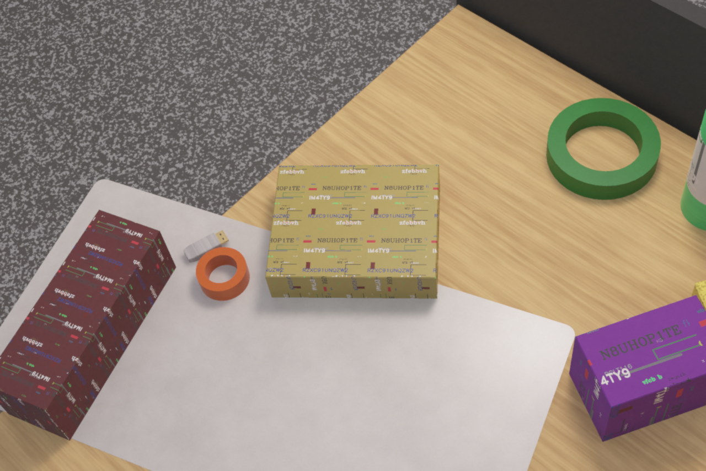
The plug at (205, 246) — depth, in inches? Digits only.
42.4
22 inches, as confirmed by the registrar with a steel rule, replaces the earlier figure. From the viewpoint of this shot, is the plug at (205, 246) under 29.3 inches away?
yes
